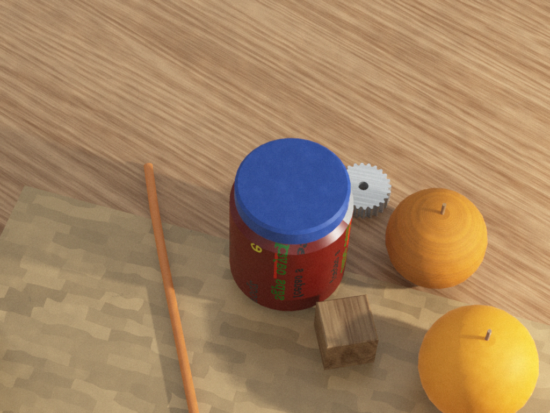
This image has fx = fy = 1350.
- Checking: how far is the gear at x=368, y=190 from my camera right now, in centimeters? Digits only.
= 92
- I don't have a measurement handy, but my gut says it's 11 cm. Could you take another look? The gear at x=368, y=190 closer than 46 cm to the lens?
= Nope
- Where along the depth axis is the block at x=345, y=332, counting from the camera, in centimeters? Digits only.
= 84
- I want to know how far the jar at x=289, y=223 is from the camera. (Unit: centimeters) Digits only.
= 80
